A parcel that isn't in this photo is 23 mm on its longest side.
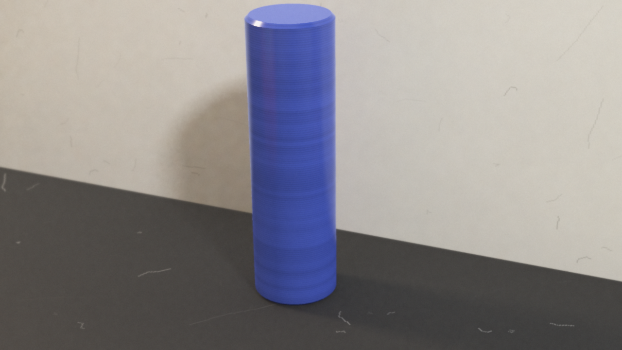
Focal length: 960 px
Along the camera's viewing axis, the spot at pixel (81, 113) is 369 mm out.
